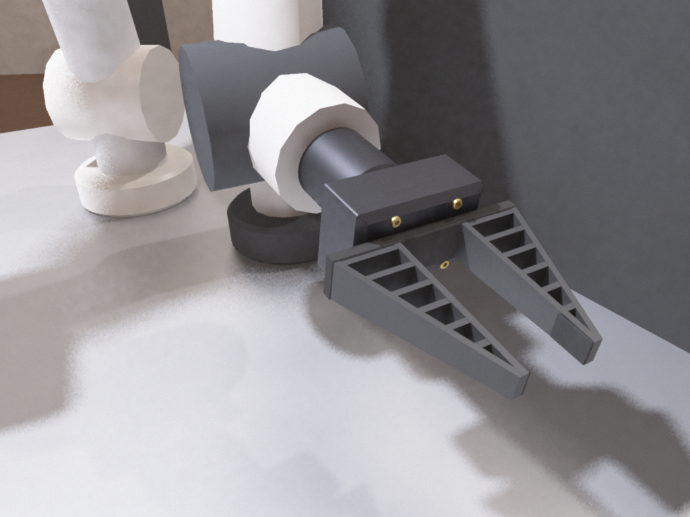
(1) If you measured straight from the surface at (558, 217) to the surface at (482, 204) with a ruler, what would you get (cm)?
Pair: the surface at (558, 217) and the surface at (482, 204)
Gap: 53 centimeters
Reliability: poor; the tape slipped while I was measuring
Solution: 8.2 centimeters
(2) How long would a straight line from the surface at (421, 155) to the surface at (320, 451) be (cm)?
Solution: 32.1 centimeters
